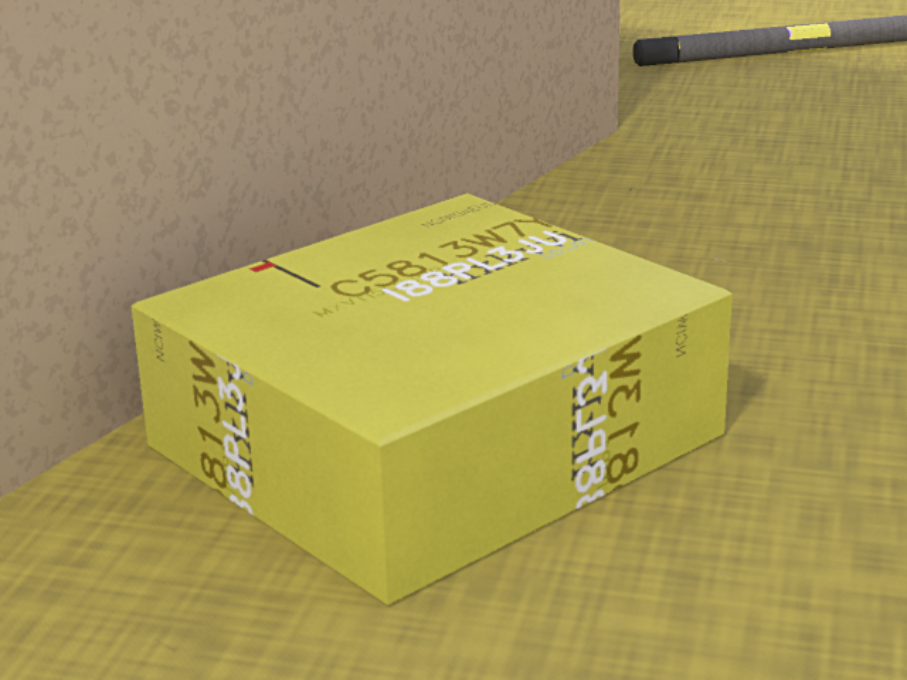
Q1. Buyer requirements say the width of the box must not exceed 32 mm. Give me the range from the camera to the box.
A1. I'd estimate 260 mm.

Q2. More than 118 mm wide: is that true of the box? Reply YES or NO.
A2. NO

